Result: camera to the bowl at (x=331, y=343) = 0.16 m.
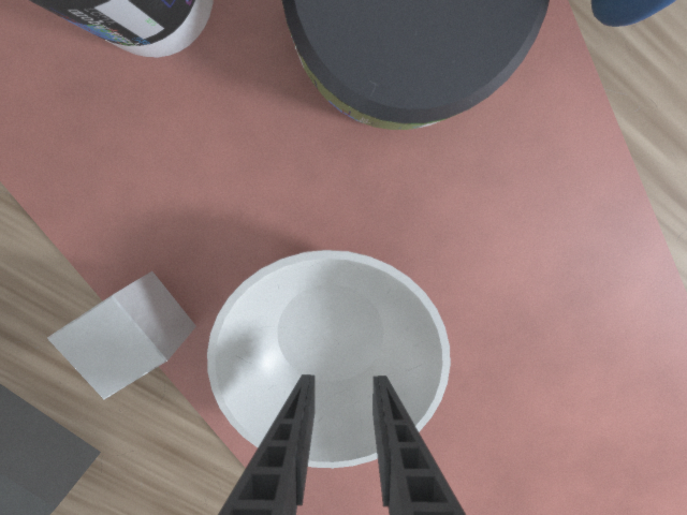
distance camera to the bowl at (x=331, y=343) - 0.16 m
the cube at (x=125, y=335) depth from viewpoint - 0.129 m
